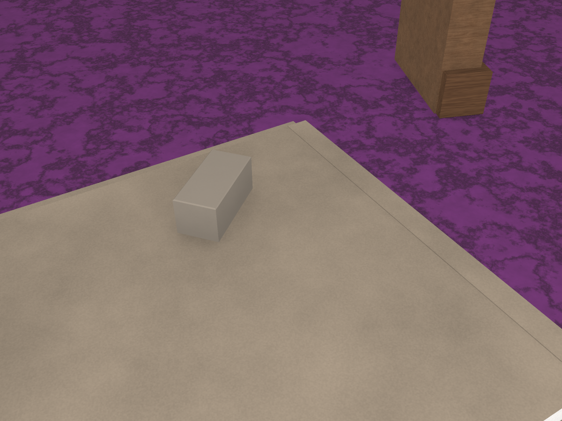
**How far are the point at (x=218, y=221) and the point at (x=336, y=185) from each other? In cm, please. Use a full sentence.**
The segment joining the point at (x=218, y=221) and the point at (x=336, y=185) has a length of 6.7 centimeters.

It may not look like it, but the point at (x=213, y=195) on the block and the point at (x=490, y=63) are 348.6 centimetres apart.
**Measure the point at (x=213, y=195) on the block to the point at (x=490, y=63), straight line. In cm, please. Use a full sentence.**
The 3D distance between the point at (x=213, y=195) on the block and the point at (x=490, y=63) comes to 348.6 centimeters.

